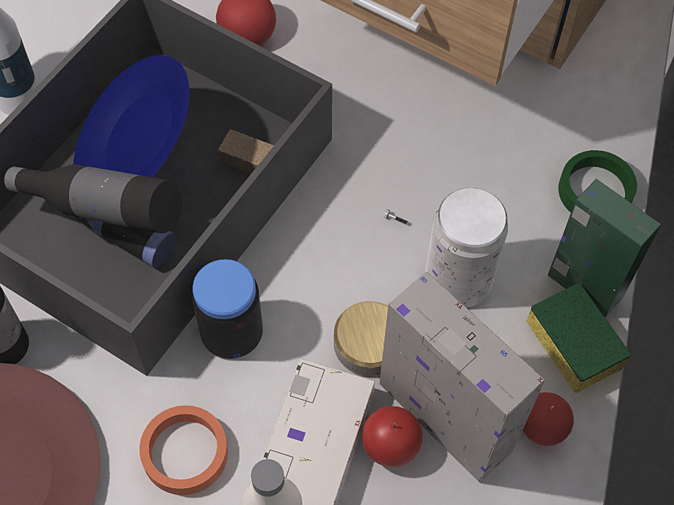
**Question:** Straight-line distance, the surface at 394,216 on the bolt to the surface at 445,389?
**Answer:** 12.7 in

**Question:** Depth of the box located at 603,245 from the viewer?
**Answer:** 48.7 in

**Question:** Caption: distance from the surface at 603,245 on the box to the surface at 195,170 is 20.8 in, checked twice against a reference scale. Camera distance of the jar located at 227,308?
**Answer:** 47.7 in

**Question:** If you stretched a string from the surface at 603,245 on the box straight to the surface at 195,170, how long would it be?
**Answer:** 20.8 in

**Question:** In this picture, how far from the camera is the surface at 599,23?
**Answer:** 61.6 in

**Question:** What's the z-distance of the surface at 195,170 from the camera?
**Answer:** 56.5 in

